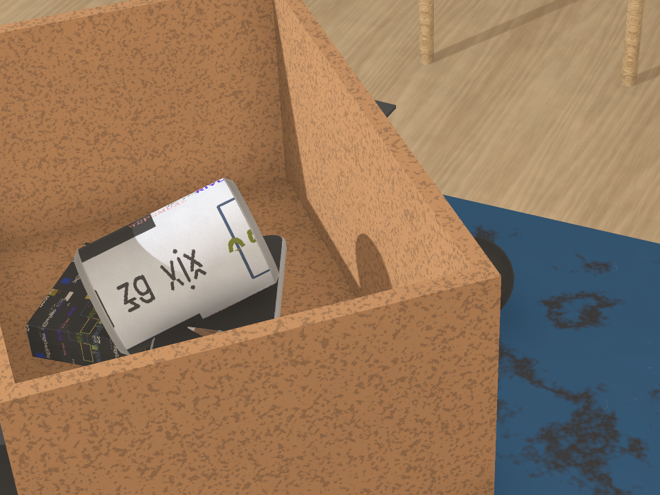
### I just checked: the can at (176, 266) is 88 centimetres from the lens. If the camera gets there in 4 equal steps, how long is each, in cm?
It works out to 22 centimetres.

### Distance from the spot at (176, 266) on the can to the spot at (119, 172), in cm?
Straight line: 22 centimetres.

